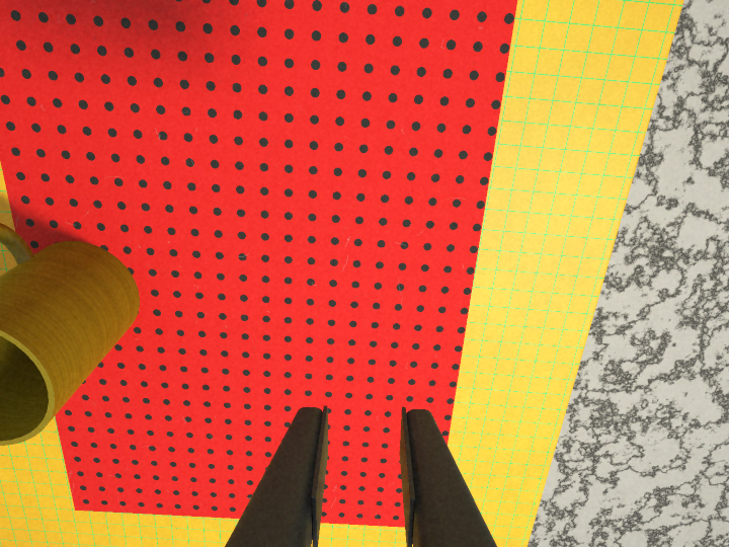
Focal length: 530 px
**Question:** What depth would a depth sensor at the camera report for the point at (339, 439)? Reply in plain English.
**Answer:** I'd say 40.3 cm.

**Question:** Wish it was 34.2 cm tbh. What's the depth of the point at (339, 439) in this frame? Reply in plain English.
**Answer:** Looks like 40.3 cm.

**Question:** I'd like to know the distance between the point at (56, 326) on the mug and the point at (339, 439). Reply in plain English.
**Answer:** My estimate is 21.6 cm.

